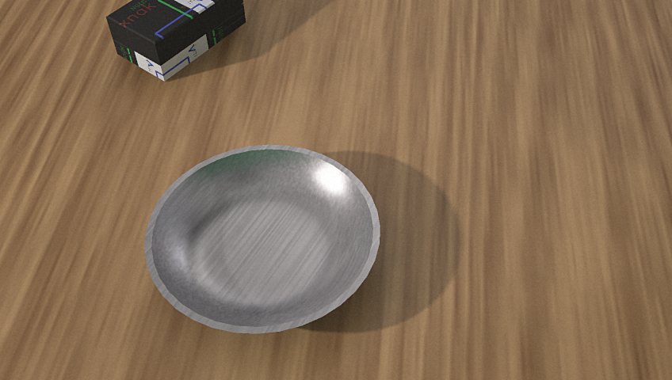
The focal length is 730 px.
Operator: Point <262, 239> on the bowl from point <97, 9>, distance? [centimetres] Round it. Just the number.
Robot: 21
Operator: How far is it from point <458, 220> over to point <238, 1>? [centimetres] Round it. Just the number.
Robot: 19
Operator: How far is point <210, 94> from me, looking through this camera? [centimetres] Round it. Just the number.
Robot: 39
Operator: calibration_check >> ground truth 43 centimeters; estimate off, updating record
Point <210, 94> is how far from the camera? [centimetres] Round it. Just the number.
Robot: 43
